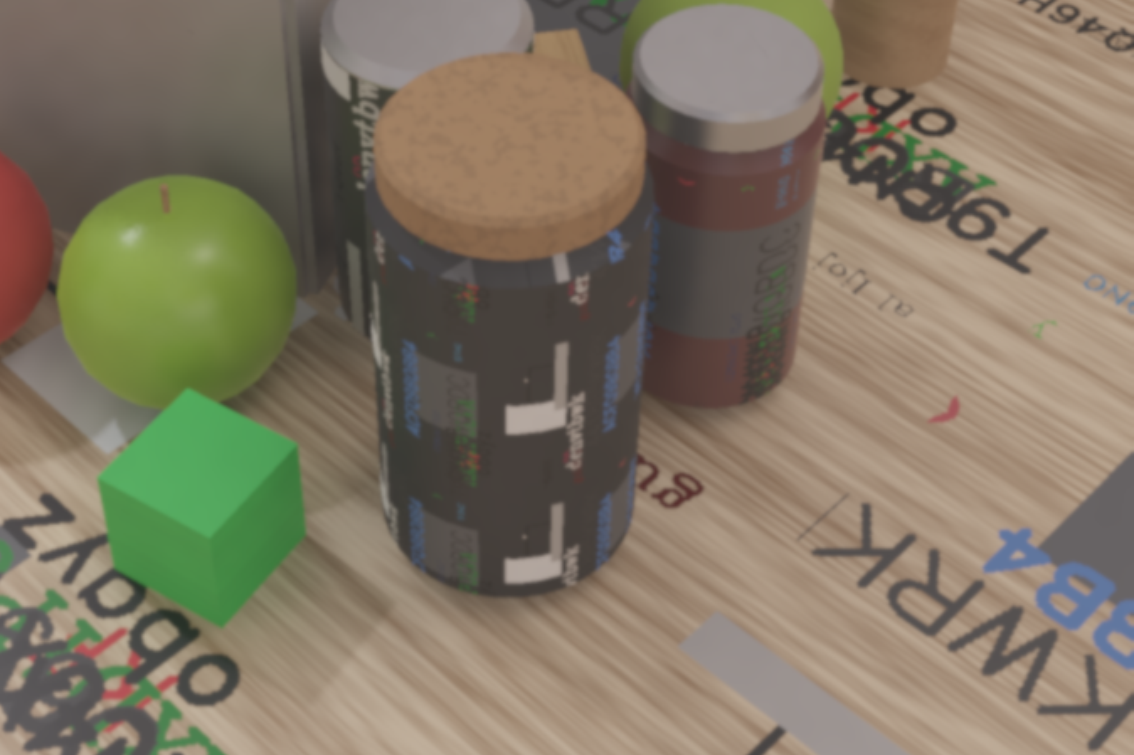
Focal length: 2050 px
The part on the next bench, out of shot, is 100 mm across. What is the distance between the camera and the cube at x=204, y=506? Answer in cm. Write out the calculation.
Physical span ≈ 5.8 cm
Endpoints: (133, 441), (275, 568)
Span in the image = √((275 − 133)² + (568 − 441)²) = 191 px
Distance from the camera = focal length × physical span / span in the image = 2050 × 5.8 / 191 = 62.3 cm
